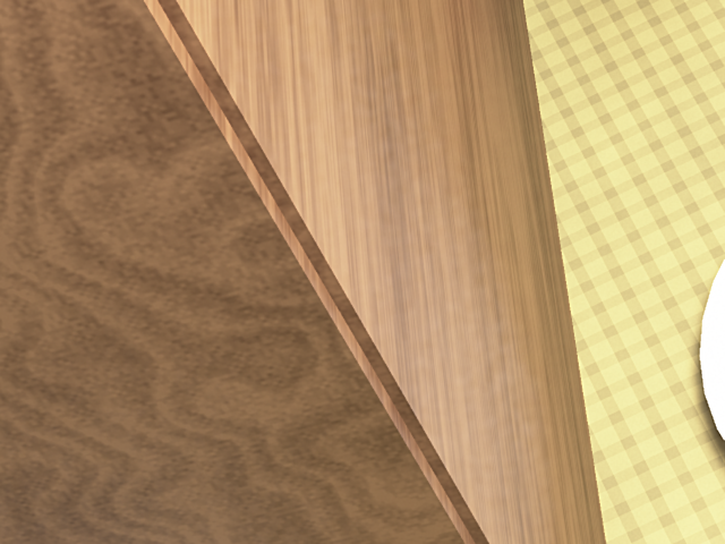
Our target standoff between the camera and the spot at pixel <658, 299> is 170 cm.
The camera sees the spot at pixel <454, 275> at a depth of 69.6 cm.
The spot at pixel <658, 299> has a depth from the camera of 90 cm.
